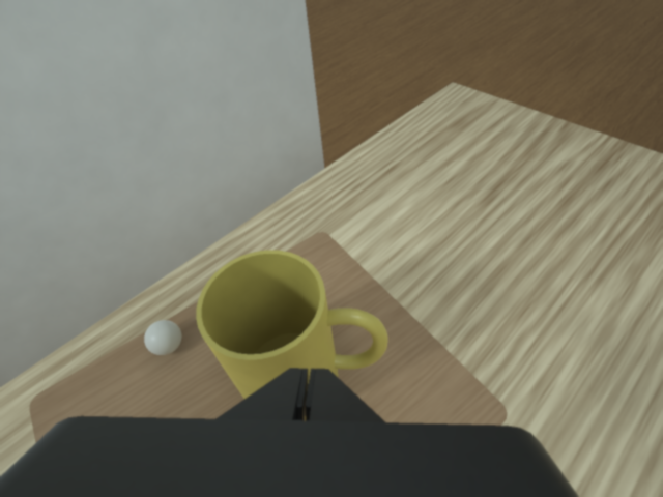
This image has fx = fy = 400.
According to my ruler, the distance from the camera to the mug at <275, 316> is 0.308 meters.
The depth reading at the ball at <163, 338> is 0.314 meters.
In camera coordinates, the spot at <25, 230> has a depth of 0.587 meters.
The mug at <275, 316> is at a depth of 0.308 meters.
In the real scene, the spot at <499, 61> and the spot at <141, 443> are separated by 2.384 meters, point to point.
